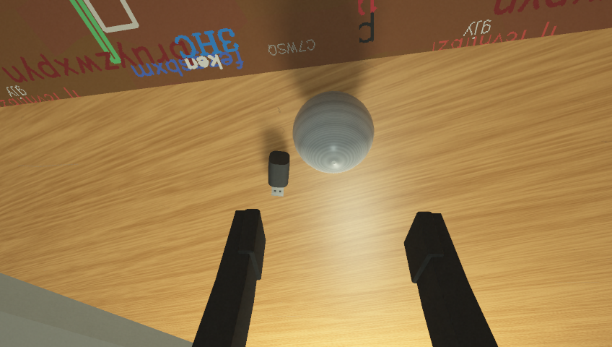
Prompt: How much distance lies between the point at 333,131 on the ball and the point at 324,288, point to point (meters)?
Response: 0.27 metres

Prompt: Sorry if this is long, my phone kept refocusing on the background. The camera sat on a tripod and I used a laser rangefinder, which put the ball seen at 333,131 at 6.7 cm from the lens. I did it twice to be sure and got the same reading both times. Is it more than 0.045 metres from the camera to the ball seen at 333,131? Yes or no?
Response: Yes

